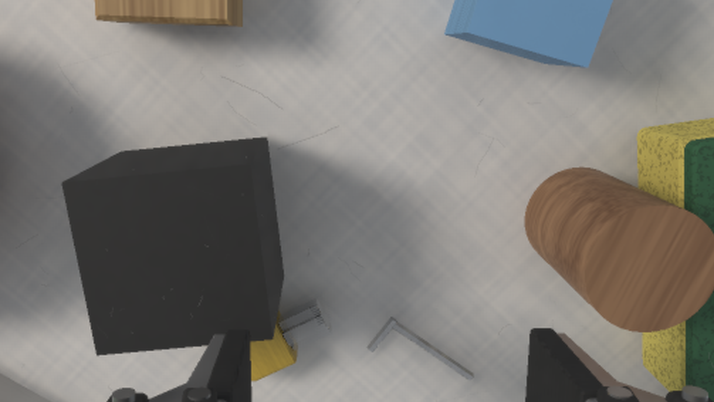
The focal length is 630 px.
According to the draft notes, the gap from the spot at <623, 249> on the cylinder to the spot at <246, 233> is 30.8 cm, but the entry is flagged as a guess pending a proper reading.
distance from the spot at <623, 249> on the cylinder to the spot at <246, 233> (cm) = 10
